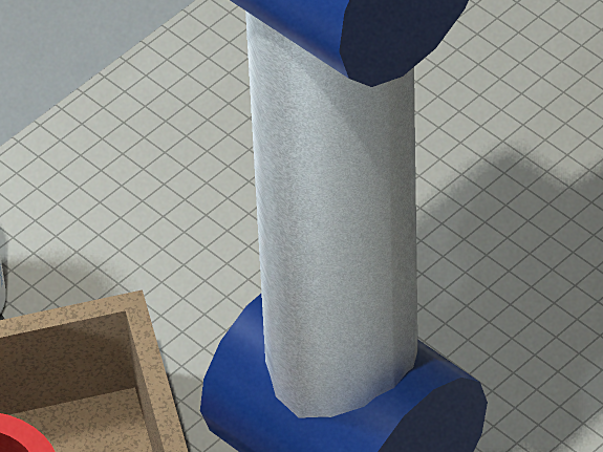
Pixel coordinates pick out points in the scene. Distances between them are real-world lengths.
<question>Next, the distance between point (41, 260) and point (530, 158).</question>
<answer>1 foot.</answer>
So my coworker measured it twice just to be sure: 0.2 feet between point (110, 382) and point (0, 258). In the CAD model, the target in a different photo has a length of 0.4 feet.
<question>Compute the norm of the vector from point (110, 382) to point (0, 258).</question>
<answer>0.2 feet.</answer>
